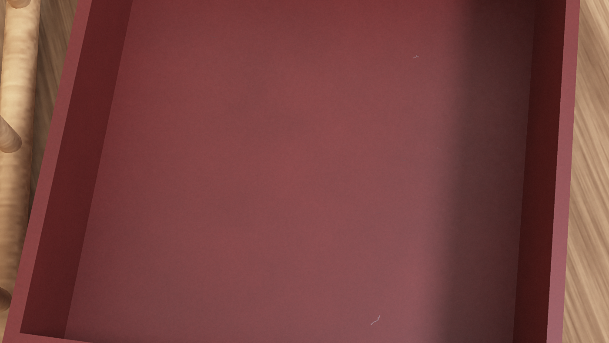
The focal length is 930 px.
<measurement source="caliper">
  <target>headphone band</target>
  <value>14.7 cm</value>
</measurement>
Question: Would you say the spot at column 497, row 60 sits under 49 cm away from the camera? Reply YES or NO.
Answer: YES

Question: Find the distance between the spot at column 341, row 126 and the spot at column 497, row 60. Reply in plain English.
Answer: approx 5.8 cm

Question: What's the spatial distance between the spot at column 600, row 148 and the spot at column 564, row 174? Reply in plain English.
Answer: Close to 5.8 cm.

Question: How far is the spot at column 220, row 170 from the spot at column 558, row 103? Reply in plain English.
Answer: 10.8 cm or so.

